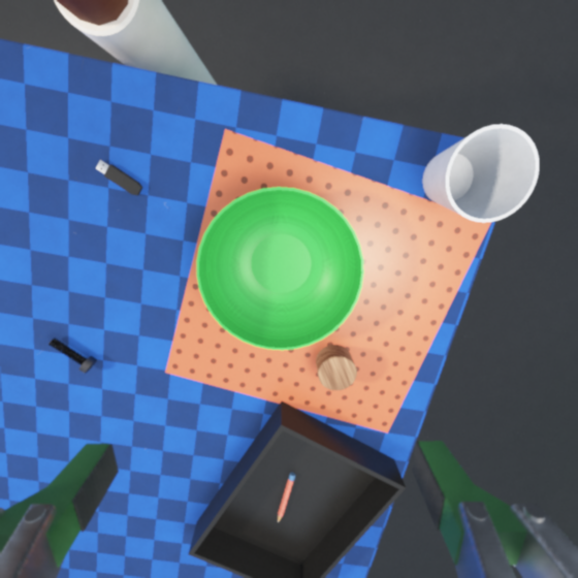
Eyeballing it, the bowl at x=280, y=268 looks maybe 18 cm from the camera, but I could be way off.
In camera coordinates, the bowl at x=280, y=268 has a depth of 42.8 cm.
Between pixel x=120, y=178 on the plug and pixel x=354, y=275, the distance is 29.9 cm.
